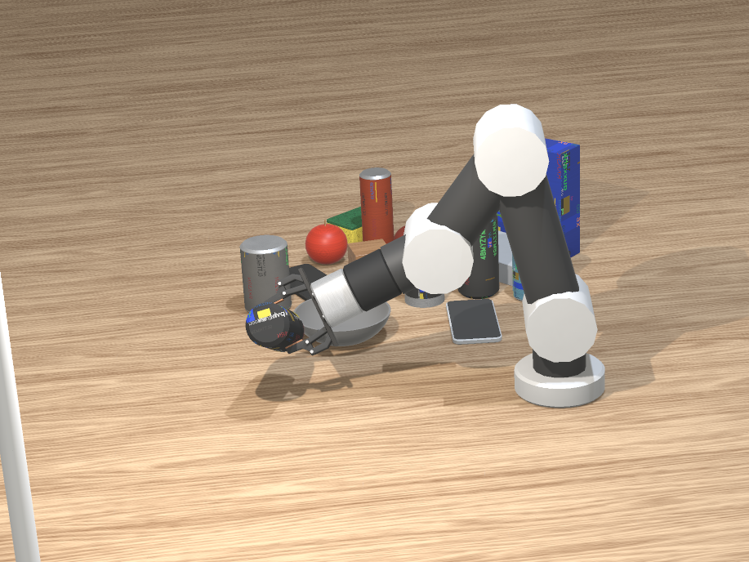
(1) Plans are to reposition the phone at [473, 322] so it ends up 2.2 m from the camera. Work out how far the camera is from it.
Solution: 2.71 m.
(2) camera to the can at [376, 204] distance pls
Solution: 2.99 m.
